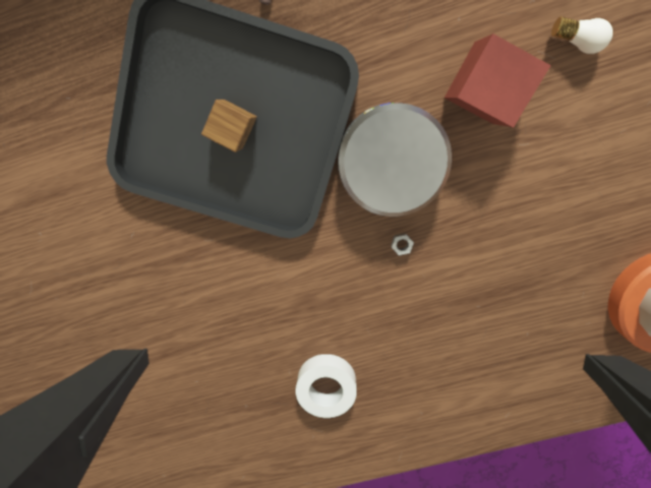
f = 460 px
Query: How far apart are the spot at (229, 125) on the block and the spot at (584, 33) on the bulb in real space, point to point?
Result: Approx. 264mm.
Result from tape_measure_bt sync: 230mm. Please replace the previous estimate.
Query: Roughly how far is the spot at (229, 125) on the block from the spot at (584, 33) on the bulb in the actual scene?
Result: 230mm.
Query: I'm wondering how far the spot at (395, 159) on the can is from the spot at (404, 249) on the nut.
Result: Approx. 76mm.
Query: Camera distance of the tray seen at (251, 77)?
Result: Approx. 317mm.
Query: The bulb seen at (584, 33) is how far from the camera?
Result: Approx. 289mm.
